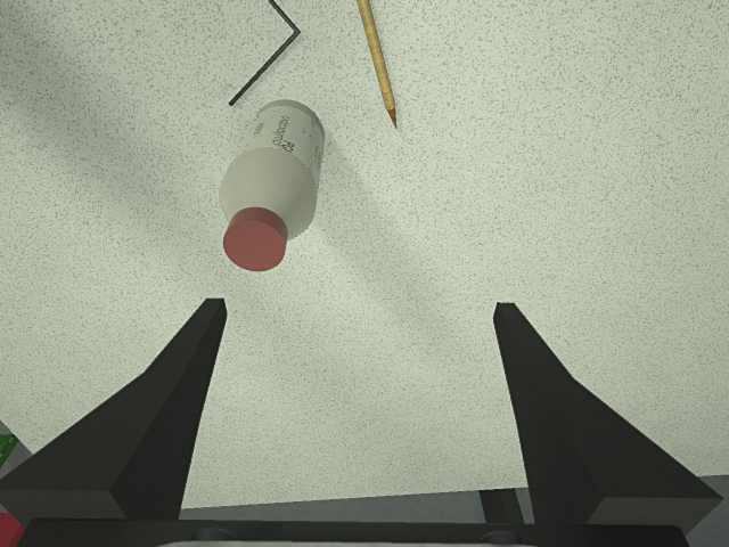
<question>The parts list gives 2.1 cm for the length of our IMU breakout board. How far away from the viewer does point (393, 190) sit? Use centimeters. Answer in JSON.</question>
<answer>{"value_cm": 36.7}</answer>
